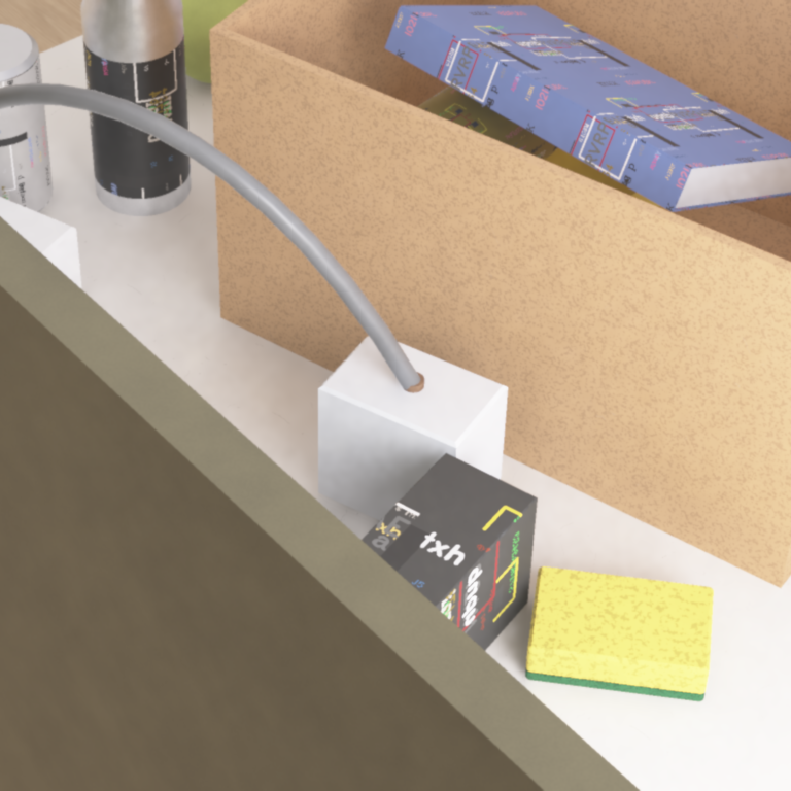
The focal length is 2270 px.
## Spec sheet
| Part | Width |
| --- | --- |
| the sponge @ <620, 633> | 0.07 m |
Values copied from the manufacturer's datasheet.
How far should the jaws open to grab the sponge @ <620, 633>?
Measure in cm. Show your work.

Actual size ≈ 7.0 cm (from the question)
There's nothing to calculate: the width is 7.0 cm.
